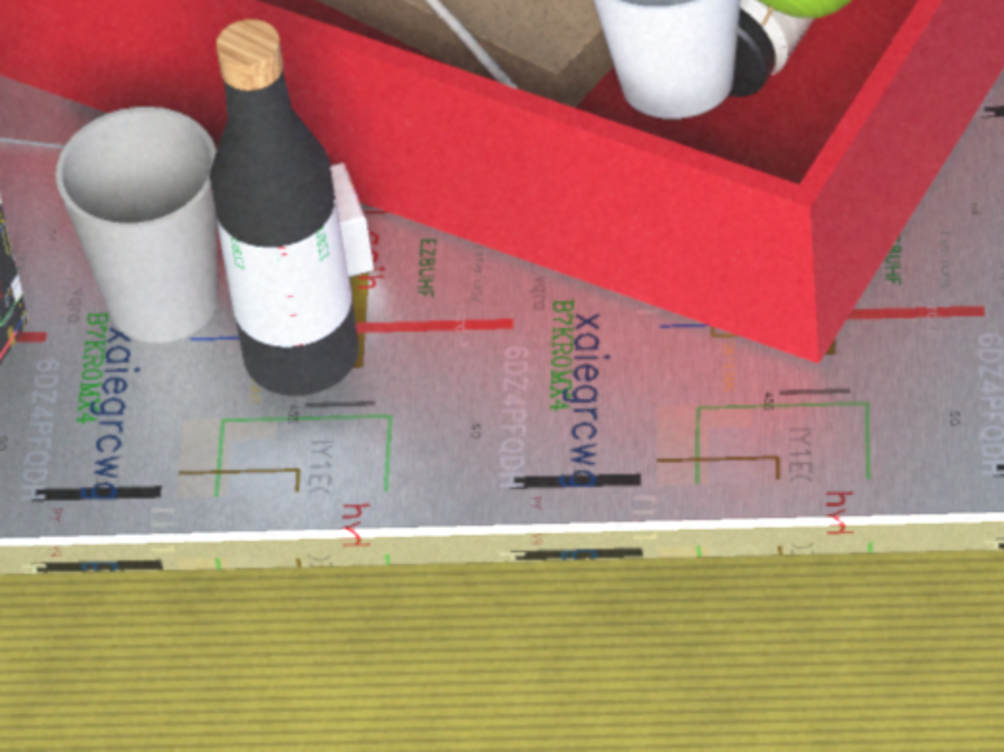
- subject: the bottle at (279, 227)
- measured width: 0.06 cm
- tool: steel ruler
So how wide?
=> That 0.06 cm doesn't fit this picture. I'd estimate 0.06 m.
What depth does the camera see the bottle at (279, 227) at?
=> 2.61 m
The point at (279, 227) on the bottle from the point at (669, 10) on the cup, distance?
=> 0.23 m
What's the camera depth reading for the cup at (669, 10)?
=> 2.68 m
